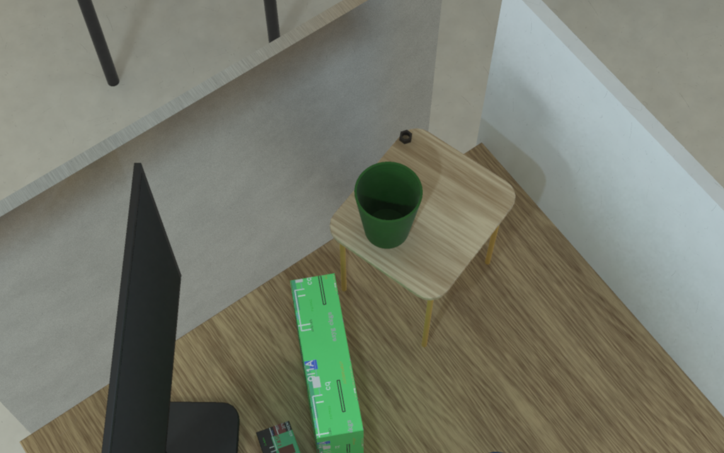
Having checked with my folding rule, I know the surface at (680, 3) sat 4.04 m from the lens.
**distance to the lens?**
4.04 m

